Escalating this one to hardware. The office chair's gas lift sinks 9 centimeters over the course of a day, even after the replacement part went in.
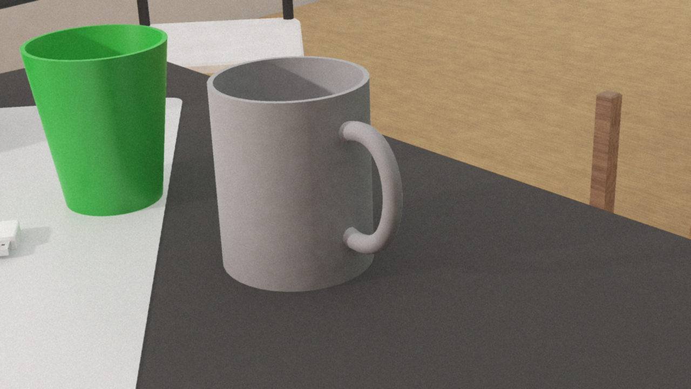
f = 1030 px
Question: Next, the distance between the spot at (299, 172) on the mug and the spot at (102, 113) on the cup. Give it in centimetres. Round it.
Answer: ~15 centimeters

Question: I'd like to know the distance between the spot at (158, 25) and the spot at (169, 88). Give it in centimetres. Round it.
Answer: ~191 centimeters

